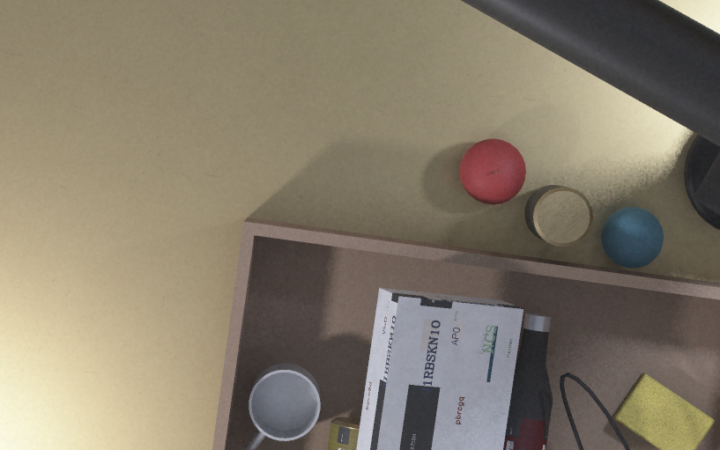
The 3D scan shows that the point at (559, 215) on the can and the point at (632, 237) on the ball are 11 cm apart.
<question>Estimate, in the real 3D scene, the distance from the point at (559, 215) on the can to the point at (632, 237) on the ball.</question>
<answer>11 cm</answer>
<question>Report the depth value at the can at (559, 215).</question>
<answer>276 cm</answer>
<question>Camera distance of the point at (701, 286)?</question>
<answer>277 cm</answer>
